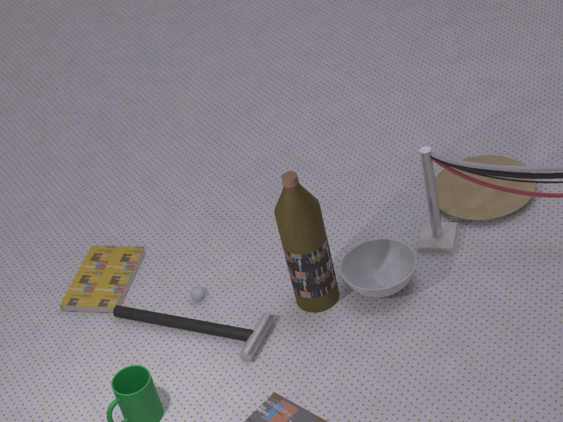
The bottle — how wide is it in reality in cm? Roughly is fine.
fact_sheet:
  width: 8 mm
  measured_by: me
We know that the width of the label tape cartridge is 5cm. About 8cm, going by the photo. Is 8 mm a typo?
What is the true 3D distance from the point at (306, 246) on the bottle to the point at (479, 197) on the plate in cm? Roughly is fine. 48cm
